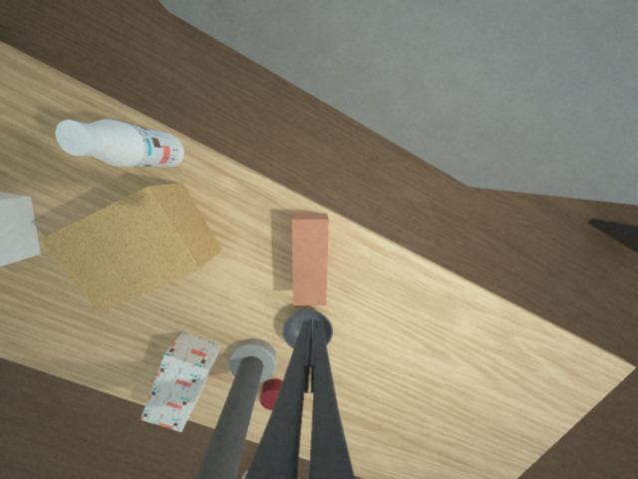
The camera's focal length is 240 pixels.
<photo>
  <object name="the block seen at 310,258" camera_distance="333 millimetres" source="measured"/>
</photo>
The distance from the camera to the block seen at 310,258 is 333 millimetres.
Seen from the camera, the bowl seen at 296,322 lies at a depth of 413 millimetres.
